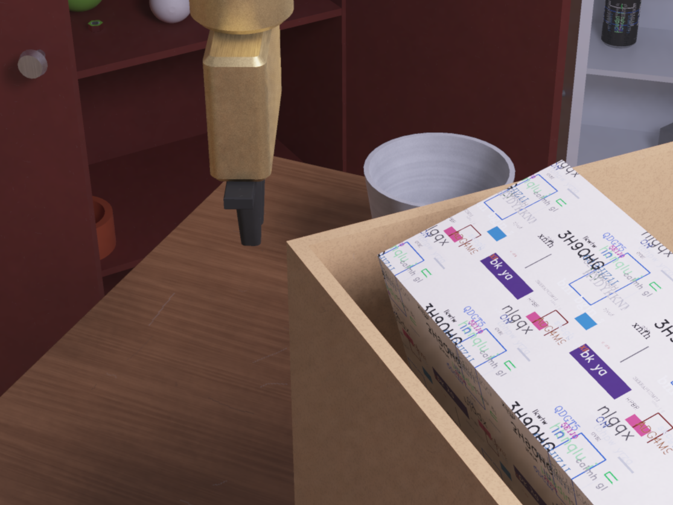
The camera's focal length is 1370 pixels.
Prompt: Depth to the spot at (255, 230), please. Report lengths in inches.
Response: 25.4 inches

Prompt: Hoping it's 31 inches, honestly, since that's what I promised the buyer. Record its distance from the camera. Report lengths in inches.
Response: 25.4 inches

